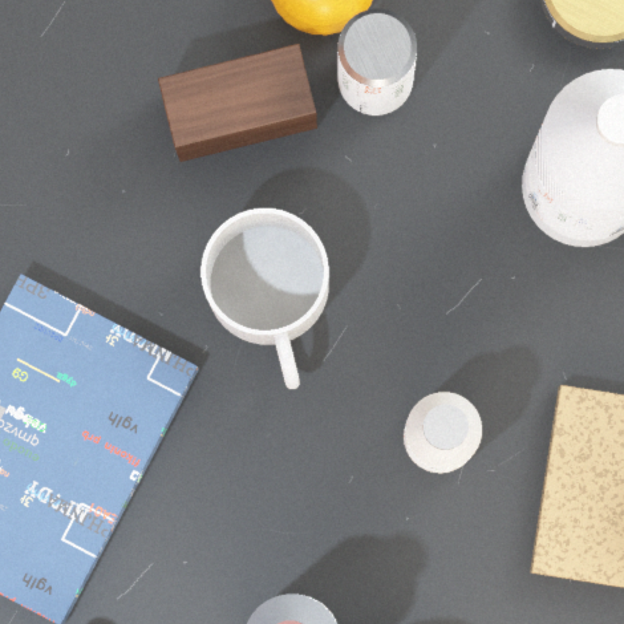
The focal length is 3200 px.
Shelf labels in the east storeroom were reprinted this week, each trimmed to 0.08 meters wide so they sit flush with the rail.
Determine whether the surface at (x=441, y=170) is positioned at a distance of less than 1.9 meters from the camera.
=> No.
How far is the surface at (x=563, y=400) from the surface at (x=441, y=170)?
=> About 0.19 meters, straight-line.
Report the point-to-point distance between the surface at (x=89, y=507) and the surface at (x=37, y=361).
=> That's roughly 0.11 meters.
